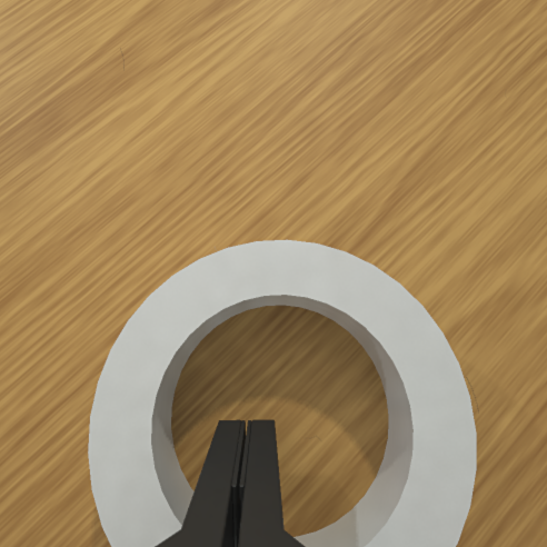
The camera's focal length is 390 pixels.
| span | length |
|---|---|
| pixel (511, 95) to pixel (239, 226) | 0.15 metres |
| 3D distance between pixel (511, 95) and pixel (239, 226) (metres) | 0.15 |
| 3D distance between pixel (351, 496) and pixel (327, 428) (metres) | 0.025 |
